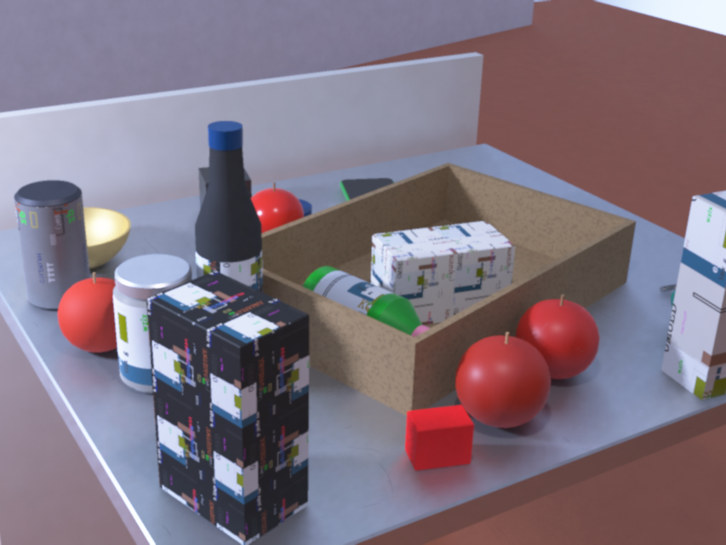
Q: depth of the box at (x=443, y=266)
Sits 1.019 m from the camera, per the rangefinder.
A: 1.019 m
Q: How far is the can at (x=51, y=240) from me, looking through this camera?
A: 1.015 m
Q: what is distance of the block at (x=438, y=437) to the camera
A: 0.817 m
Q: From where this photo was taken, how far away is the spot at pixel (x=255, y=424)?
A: 0.704 m
